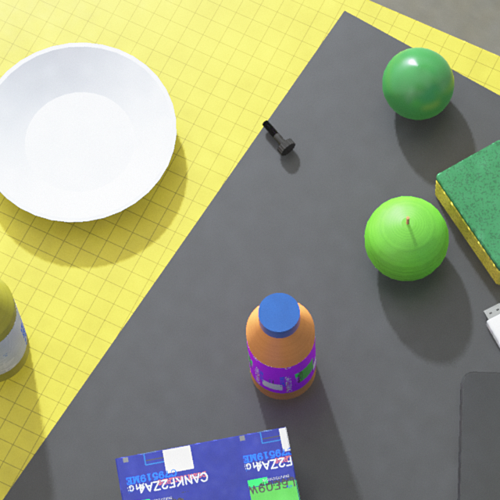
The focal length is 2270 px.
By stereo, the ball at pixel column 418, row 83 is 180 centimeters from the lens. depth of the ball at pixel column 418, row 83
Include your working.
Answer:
Depth ≈ 180.0 cm (as stated)
Answer: 180.0 cm
